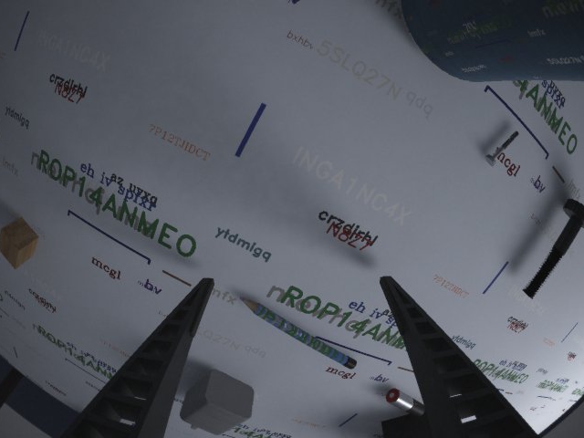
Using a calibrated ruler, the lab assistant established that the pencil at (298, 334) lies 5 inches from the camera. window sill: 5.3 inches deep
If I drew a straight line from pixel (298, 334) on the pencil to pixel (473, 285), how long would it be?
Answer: 3.5 inches
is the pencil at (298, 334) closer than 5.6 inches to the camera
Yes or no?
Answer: yes
